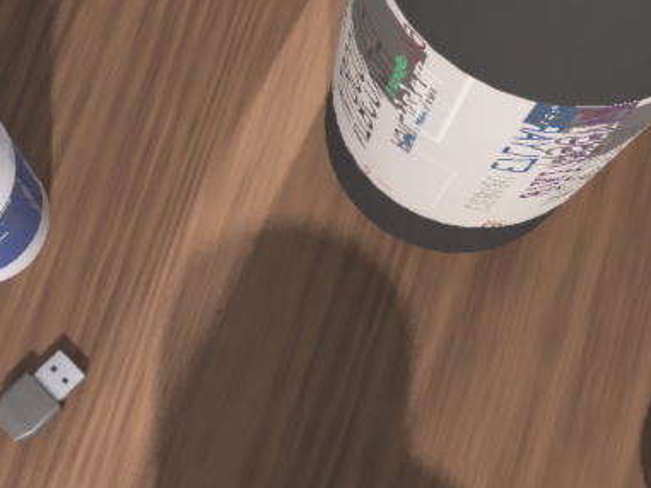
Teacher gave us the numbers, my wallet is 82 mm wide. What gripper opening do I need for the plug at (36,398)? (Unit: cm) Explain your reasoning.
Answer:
Distance ≈ 37.6 cm
Endpoints: (20, 377), (57, 414)
Size in pixels = √((57 - 20)² + (414 - 377)²) = 52 px
Focal length ≈ 1190 px
True size = distance · size in pixels / focal length = 37.6 · 52 / 1190 = 1.6 cm
